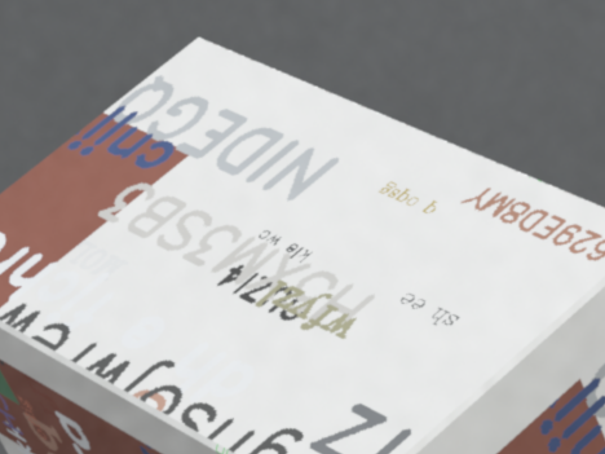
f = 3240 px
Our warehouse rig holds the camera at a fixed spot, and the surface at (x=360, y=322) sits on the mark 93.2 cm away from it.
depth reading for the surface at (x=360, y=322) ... 93.2 cm
